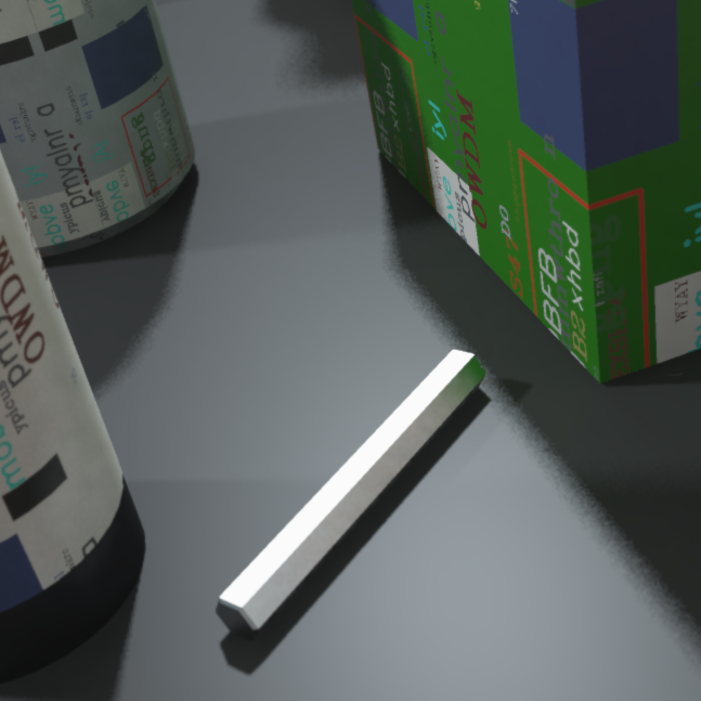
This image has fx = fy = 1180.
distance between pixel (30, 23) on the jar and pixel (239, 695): 17.5 cm
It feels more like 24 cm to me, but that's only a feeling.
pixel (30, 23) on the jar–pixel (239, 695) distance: 17.5 cm
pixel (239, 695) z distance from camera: 18.3 cm
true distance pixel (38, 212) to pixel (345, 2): 18.6 cm
